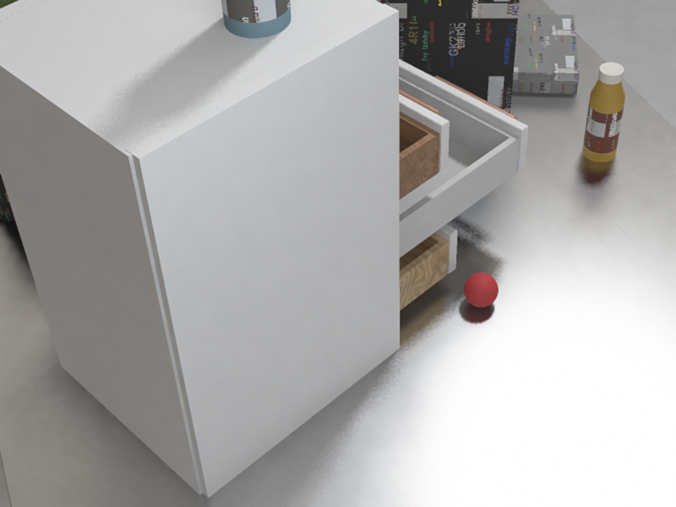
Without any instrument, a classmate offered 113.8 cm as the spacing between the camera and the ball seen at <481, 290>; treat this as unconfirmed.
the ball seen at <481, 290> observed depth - 127.6 cm.
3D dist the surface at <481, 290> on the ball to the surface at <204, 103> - 50.4 cm.
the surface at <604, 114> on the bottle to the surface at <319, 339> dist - 53.9 cm.
